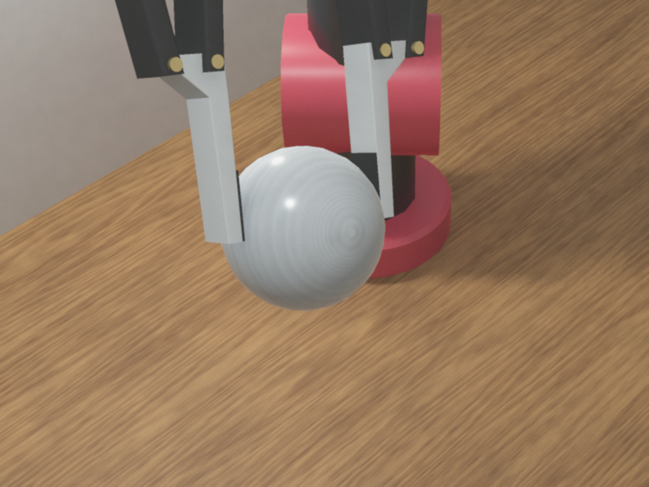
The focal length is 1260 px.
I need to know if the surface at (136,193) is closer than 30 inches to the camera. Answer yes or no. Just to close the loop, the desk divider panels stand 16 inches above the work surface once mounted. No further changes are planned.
no
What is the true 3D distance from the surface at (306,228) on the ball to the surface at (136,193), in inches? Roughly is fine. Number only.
26
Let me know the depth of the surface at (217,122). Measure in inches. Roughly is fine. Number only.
16
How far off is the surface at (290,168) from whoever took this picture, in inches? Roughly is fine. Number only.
16
